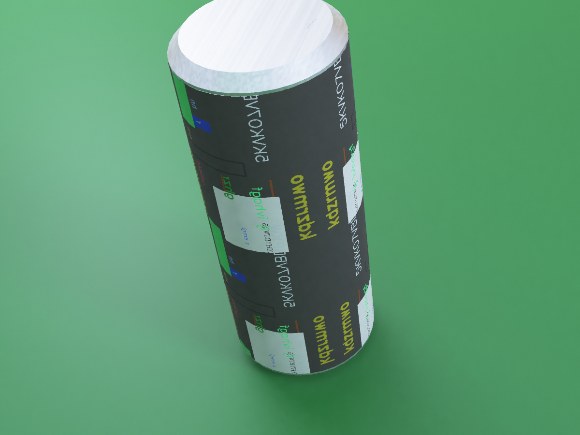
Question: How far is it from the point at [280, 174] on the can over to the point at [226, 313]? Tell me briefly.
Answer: Roughly 112 millimetres in a straight line.

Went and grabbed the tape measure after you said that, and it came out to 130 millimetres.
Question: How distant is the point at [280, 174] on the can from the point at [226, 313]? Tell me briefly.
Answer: It comes to 130 millimetres.

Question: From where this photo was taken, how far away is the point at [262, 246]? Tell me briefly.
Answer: The depth is 326 millimetres.

